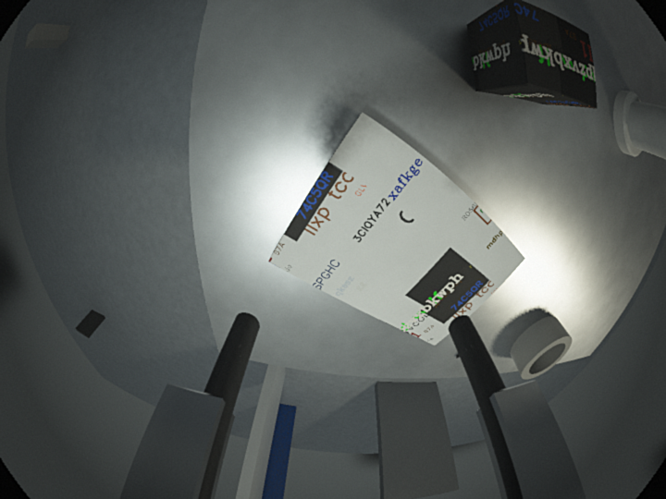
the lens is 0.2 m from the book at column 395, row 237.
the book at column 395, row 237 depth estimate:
0.2 m
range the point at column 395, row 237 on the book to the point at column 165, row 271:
1.756 m
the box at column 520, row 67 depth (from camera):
0.089 m
